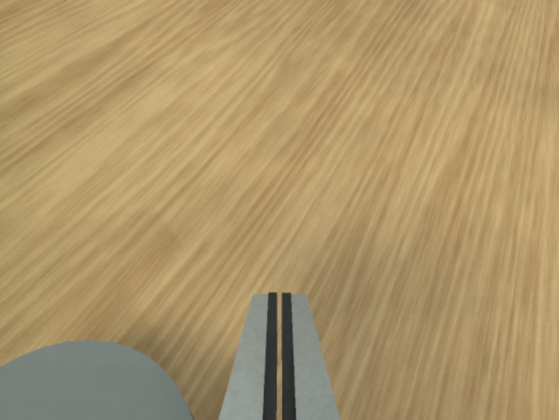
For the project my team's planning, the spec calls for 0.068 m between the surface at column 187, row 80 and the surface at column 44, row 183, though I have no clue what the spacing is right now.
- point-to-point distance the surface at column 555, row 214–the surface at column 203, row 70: 0.162 m.
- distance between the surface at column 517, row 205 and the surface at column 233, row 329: 0.117 m.
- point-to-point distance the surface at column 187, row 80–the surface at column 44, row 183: 0.078 m.
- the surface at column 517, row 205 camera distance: 0.151 m.
